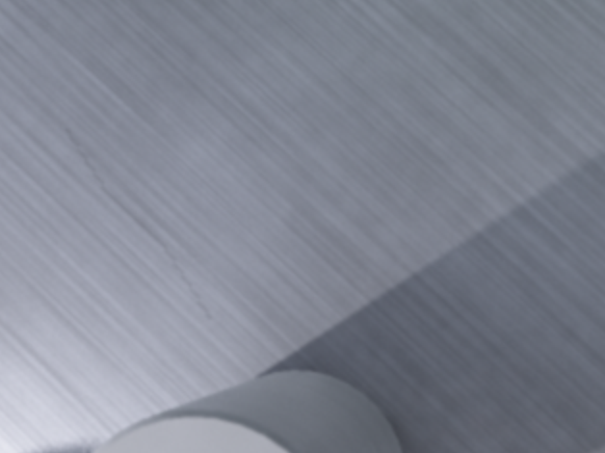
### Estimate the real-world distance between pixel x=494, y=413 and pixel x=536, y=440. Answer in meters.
That's roughly 0.009 m.

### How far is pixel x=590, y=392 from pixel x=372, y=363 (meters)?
About 0.042 m.

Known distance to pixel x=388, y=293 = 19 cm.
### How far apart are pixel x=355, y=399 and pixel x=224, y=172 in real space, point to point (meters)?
0.053 m

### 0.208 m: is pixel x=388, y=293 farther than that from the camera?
nope

